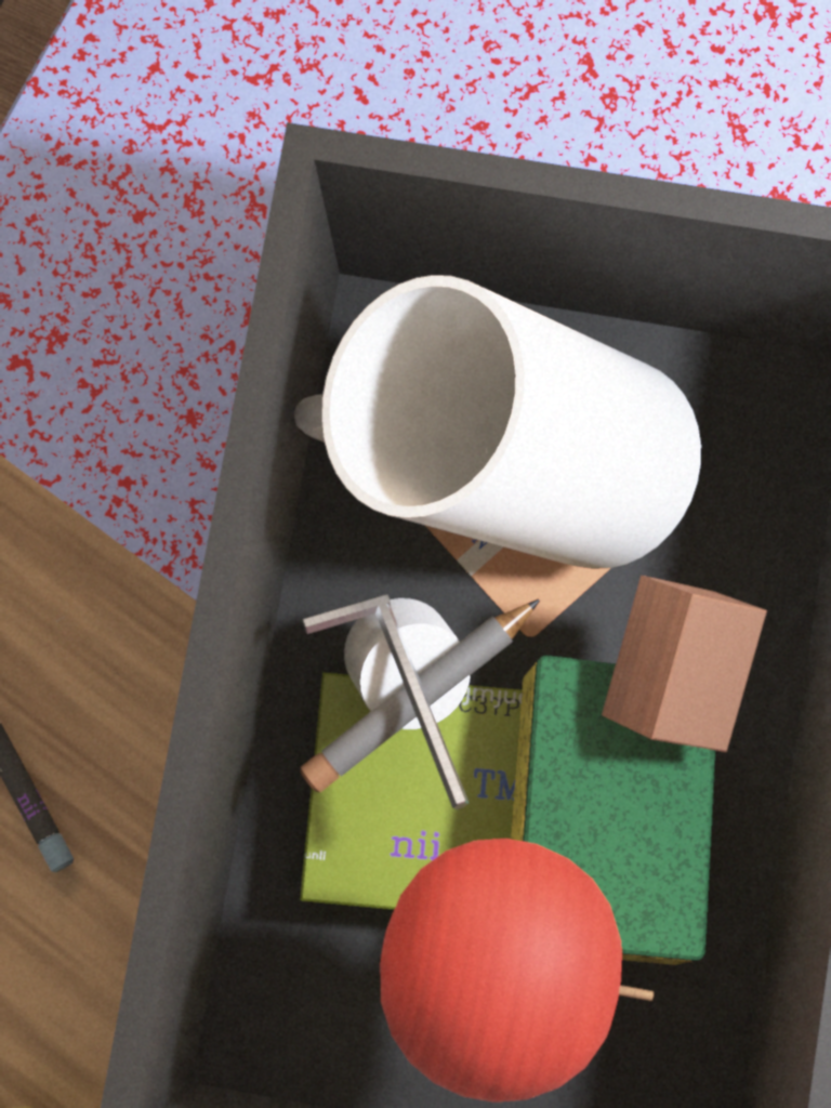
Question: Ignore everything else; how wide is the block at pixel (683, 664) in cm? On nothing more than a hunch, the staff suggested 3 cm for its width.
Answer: 4

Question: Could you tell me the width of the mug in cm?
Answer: 7

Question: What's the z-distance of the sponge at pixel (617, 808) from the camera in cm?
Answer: 61

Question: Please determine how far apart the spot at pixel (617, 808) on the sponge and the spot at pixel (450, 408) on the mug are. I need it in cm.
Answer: 14

